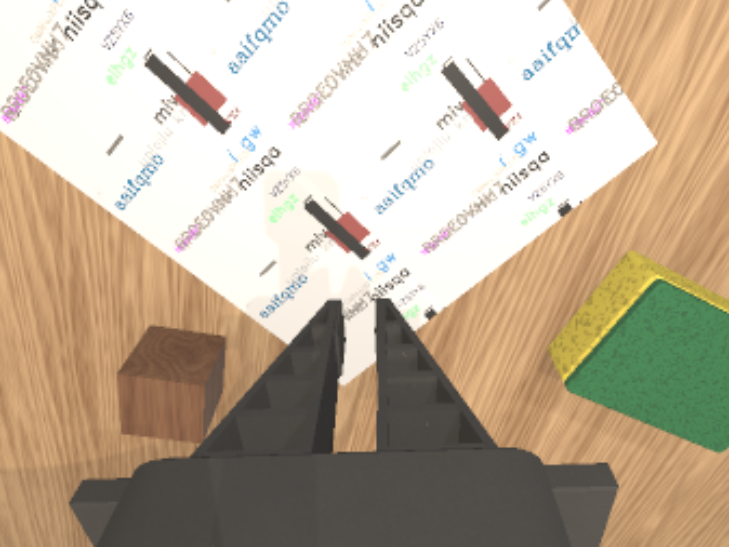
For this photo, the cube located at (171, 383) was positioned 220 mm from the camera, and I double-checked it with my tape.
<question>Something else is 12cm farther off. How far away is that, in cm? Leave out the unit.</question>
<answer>34</answer>
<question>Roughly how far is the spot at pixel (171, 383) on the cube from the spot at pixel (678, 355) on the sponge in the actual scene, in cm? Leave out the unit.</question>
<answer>22.3</answer>
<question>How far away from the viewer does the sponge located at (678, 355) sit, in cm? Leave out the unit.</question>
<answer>21.3</answer>
